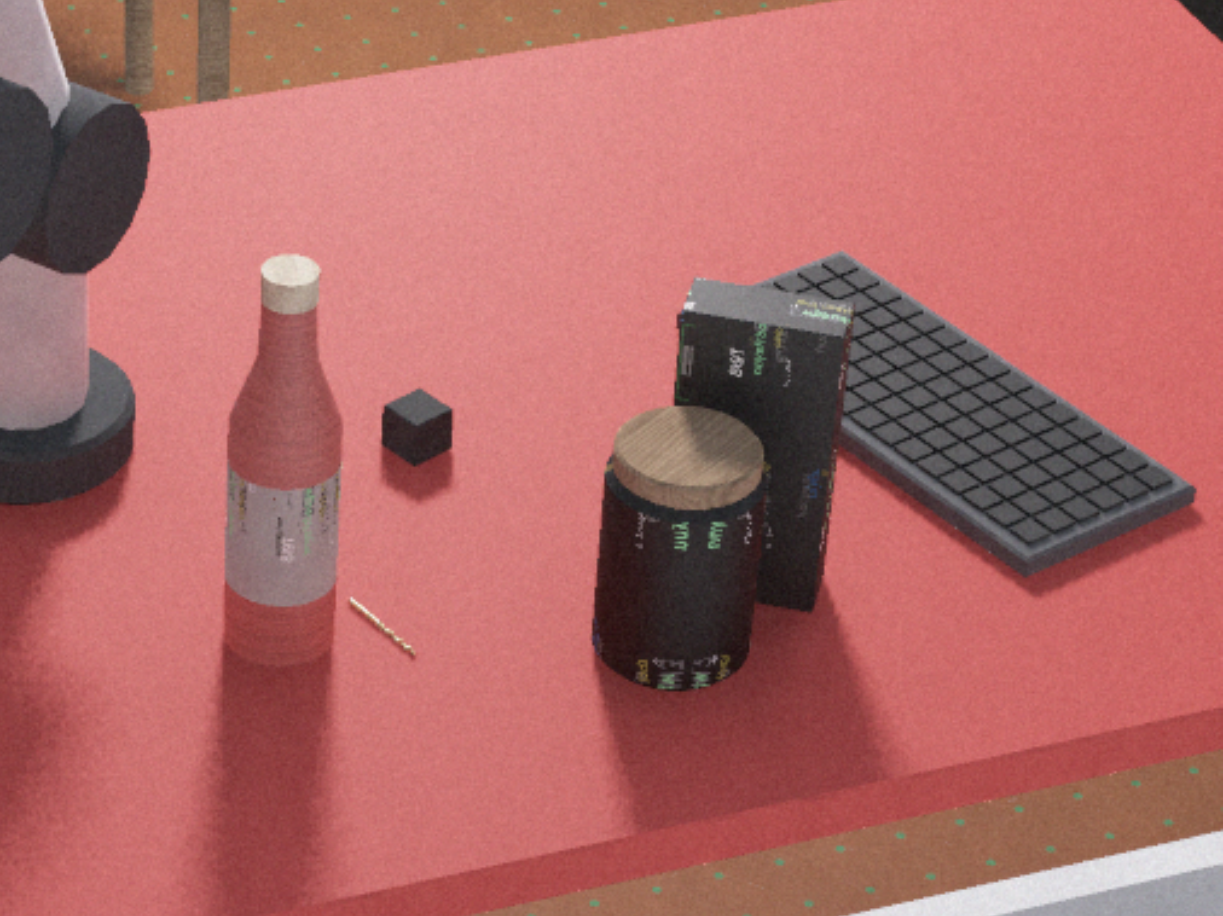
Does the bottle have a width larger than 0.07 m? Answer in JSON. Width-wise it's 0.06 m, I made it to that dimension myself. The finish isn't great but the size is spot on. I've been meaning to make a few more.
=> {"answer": false}
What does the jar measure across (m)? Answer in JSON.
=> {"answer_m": 0.08}
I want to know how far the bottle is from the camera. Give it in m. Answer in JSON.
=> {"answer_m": 2.38}
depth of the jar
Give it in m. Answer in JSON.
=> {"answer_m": 2.38}
